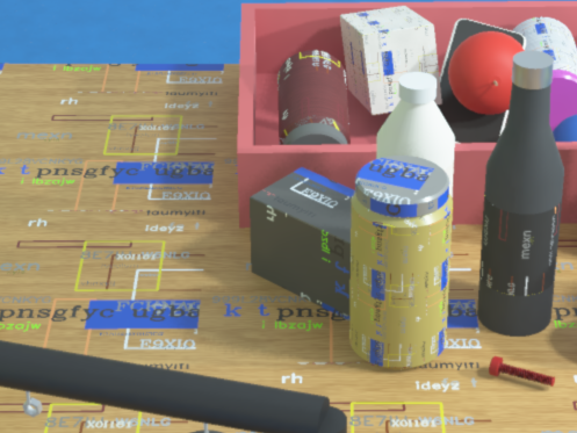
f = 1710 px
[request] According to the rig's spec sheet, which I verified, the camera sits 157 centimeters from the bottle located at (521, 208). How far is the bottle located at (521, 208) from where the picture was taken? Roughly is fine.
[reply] 157 centimeters.
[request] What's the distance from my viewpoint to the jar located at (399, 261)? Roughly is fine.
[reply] Approx. 153 centimeters.
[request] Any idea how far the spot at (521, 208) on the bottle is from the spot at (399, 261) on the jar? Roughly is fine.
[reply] Approx. 13 centimeters.
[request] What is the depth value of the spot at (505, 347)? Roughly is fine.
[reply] Approx. 163 centimeters.
